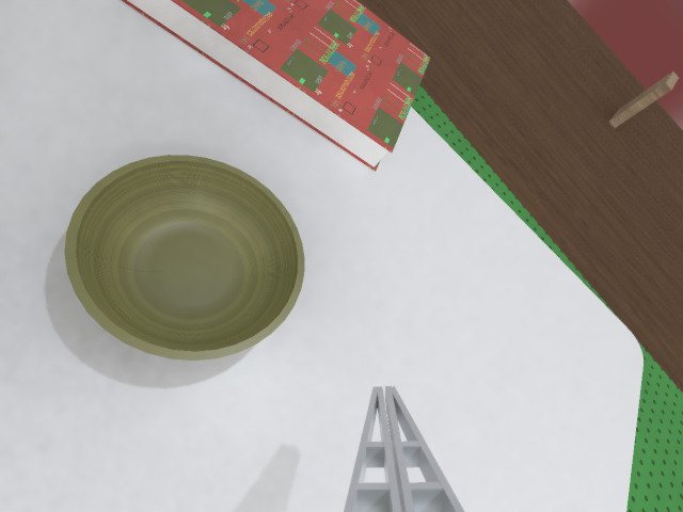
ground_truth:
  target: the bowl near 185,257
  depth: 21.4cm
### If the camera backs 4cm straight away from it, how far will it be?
25.4cm

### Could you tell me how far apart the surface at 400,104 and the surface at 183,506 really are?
30.9cm

